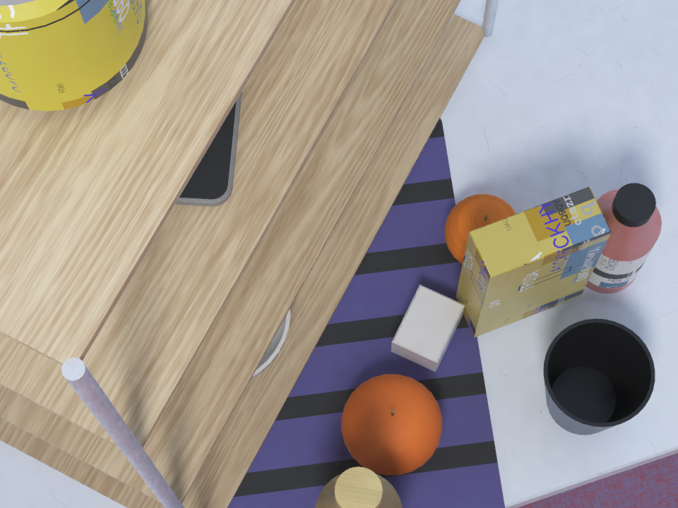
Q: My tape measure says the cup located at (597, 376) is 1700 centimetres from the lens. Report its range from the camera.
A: That 1700 centimetres doesn't fit this picture. I'd estimate 121 centimetres.
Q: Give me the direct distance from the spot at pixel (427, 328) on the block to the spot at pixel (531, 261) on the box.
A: 15 centimetres
